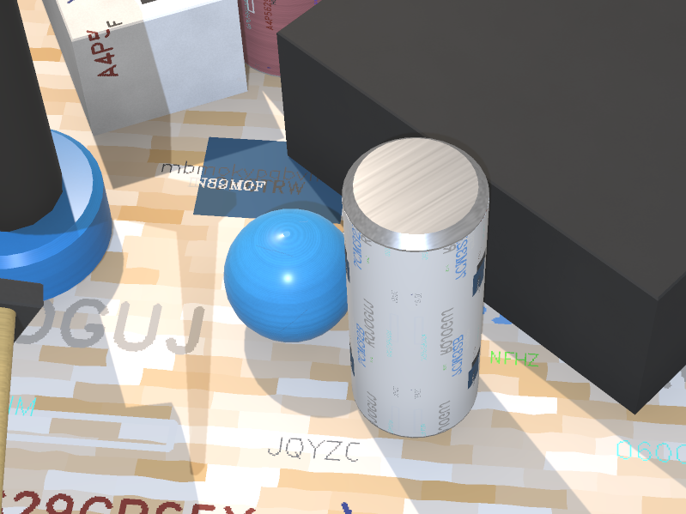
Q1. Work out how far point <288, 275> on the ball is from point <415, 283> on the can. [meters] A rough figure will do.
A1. 0.09 m

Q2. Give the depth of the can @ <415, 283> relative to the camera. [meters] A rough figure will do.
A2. 0.59 m

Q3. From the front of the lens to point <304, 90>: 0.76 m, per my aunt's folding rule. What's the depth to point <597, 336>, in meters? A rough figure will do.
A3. 0.7 m

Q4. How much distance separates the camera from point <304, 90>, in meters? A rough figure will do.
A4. 0.76 m

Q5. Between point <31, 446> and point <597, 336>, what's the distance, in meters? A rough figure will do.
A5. 0.25 m

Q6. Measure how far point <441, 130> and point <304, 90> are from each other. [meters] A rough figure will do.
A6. 0.08 m

